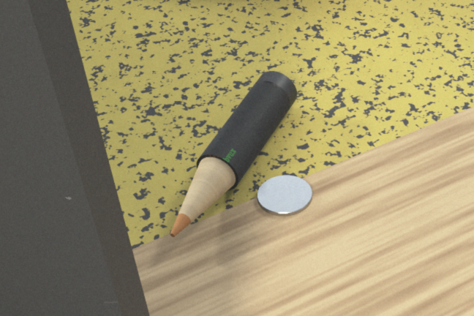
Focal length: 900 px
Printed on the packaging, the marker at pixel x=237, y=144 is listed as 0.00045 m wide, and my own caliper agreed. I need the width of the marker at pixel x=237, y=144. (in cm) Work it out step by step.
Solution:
0.00045 m can't be right, so I'll go by the picture.
Depth ≈ 34.9 cm
Opposite edges: (211, 142), (247, 169)
Apparent size = √((247 − 211)² + (169 − 142)²) = 45 px
True size = depth × apparent size / focal length = 34.9 × 45 / 900 = 1.7 cm
